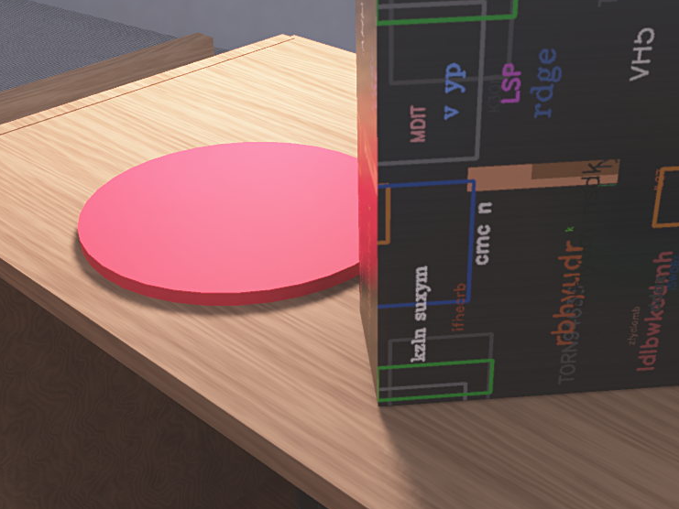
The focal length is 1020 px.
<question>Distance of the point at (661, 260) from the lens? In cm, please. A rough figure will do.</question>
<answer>21 cm</answer>
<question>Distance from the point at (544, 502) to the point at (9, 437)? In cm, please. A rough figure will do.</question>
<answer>28 cm</answer>
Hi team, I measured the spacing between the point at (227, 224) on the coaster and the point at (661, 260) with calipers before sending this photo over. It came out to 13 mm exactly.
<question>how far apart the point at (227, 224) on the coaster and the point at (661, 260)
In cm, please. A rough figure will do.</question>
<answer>That 13 mm doesn't fit this picture. I'd estimate 13 cm.</answer>
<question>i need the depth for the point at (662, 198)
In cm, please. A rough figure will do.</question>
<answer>21 cm</answer>
